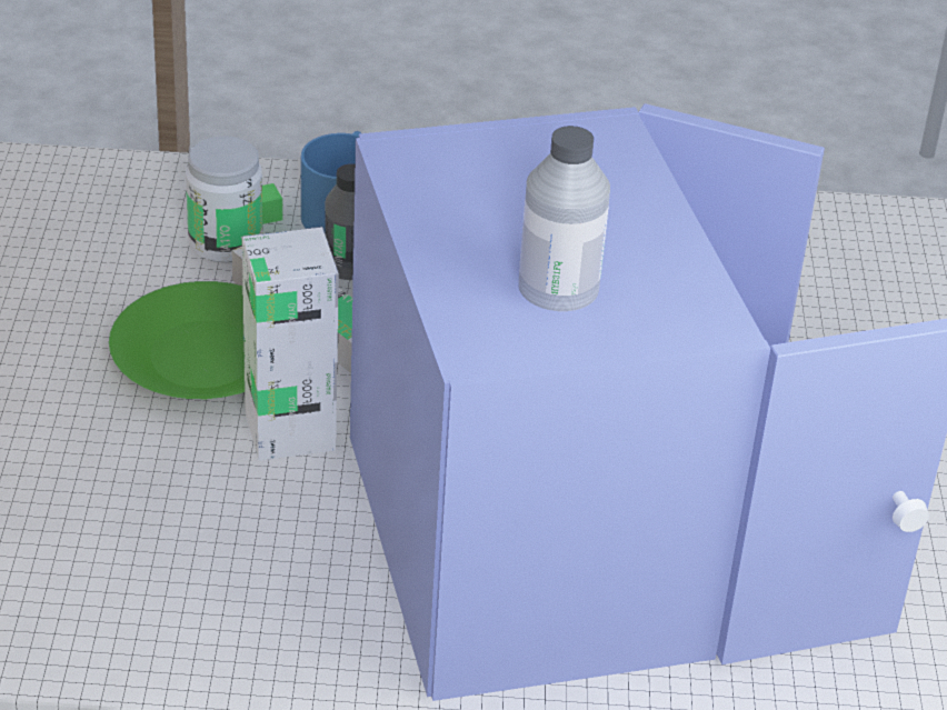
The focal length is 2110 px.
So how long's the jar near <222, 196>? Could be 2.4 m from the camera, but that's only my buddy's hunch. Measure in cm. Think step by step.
Depth ≈ 210.8 cm
Endpoints: (223, 136), (223, 261)
Size in the image = 261 - 136 = 125 px
Actual size = depth × size in the image / focal length = 210.8 × 125 / 2110 = 12.5 cm
